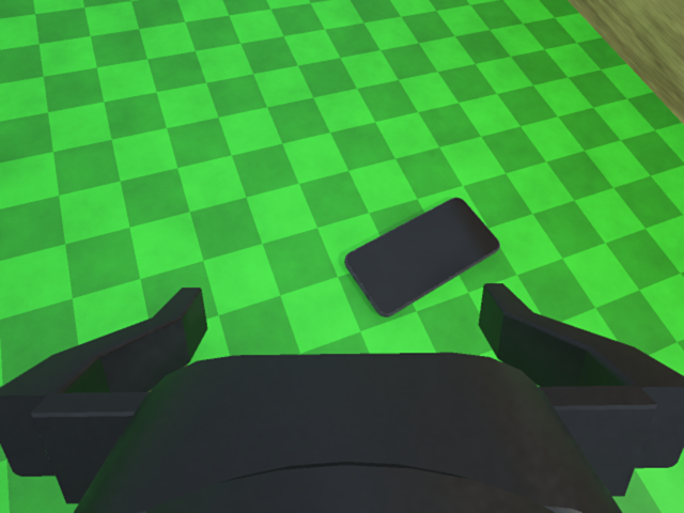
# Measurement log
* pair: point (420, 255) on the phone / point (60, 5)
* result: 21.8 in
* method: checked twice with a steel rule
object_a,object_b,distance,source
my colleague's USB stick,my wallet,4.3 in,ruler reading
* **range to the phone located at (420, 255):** 16.2 in
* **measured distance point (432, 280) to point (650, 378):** 12.6 in
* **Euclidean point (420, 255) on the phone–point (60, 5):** 21.8 in
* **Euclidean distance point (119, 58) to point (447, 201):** 16.7 in
